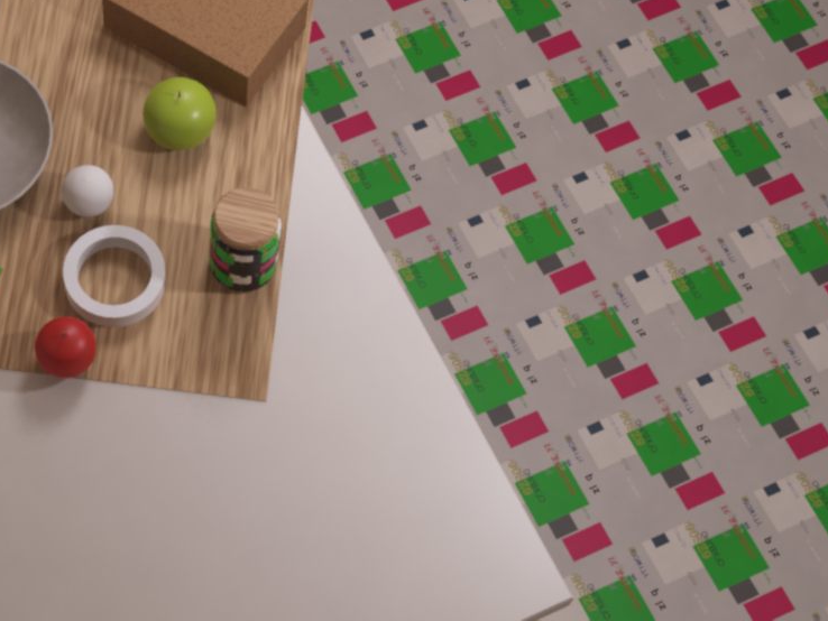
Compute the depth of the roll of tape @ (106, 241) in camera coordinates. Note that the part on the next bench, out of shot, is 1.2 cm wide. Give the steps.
Actual size: about 10.0 cm
Endpoints: (64, 276), (164, 276)
Apparent size = 164 - 64 = 100 px
Focal length: about 1880 px
Distance = focal length * actual size / apparent size = 1880 * 10.0 / 100 = 188.0 cm
